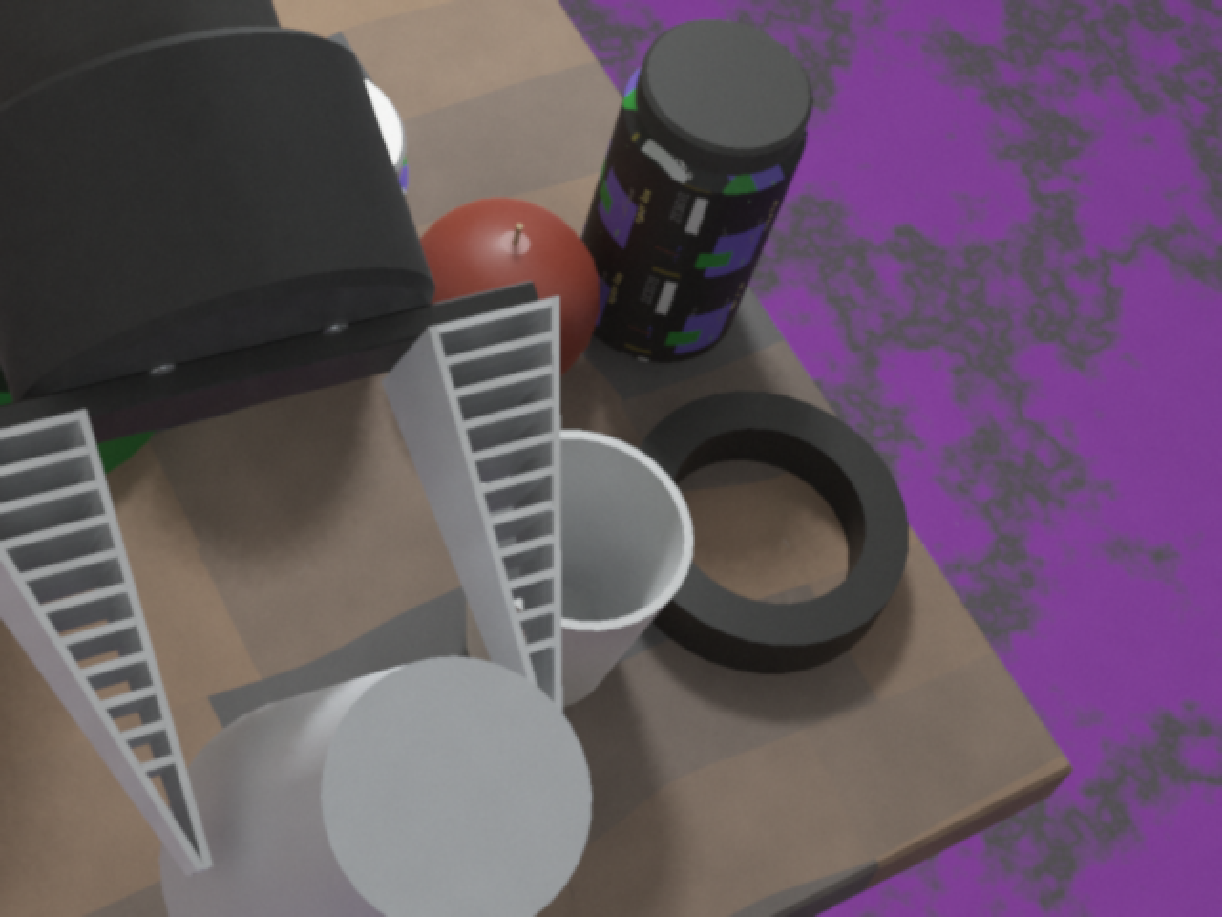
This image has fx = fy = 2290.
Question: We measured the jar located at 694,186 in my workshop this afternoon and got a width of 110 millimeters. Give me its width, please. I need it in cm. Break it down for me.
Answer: Physical size ≈ 11.0 cm, as given
No estimate is needed, so the answer is 11.0 cm.
